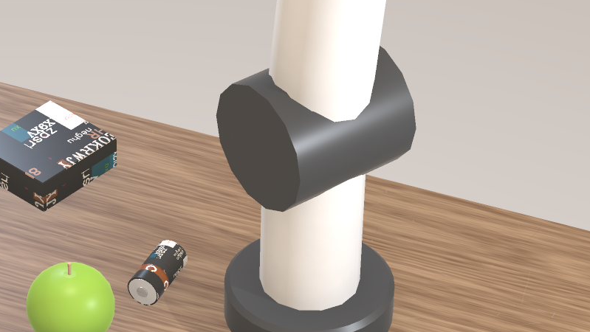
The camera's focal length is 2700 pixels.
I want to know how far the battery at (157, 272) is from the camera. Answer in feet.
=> 6.7
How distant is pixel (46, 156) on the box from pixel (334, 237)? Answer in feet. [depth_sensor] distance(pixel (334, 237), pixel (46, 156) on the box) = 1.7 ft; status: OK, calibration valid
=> 1.7
